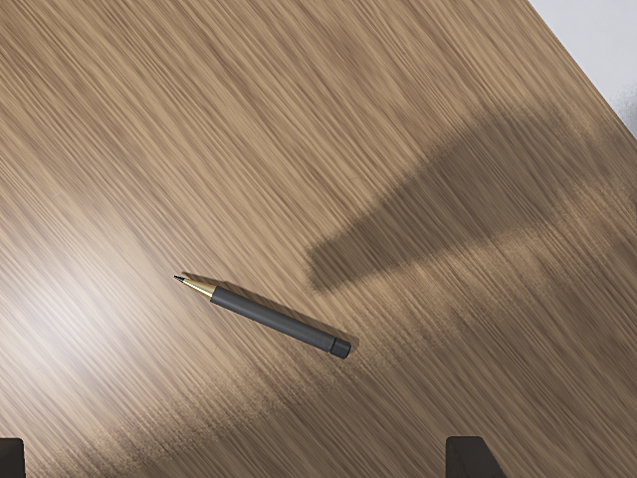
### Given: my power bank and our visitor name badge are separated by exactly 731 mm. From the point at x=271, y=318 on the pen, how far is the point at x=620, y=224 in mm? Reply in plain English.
Straight line: 173 mm.

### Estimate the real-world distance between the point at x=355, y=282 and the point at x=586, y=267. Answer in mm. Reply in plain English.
Somewhere around 112 mm.

